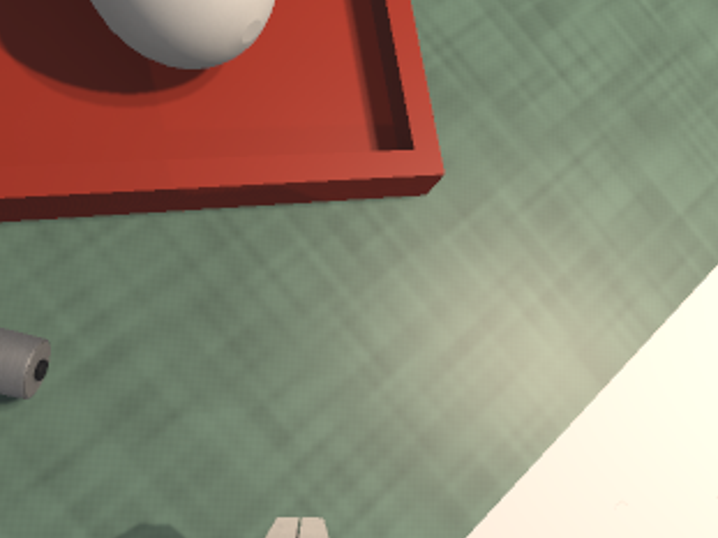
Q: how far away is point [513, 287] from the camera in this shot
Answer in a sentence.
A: Along the camera's viewing axis, point [513, 287] is 171 mm out.
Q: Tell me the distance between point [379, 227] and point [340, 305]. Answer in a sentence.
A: The Euclidean distance from point [379, 227] to point [340, 305] measures 27 mm.
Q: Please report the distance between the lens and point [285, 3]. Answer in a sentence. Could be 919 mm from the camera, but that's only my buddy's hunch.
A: The depth at point [285, 3] is 175 mm.
